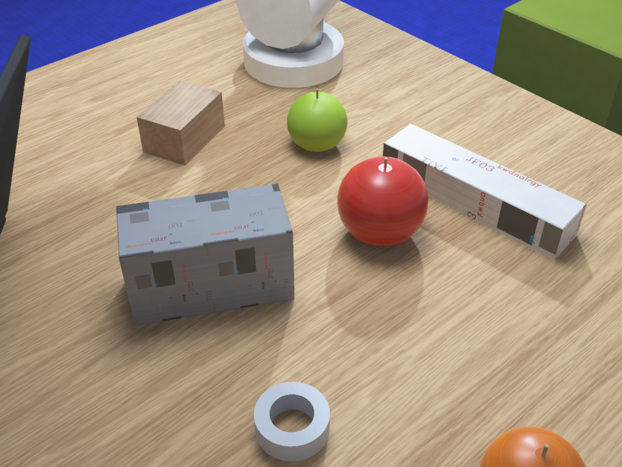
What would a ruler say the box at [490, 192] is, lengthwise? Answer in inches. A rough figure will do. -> 8 inches end to end.
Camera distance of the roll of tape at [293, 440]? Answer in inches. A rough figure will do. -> About 21 inches from the camera.
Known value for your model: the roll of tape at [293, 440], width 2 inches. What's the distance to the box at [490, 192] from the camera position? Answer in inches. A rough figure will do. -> The depth is 26 inches.
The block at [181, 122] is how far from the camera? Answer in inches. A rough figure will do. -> 29 inches from the camera.
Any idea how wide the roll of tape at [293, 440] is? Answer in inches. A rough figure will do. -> 2 inches wide.
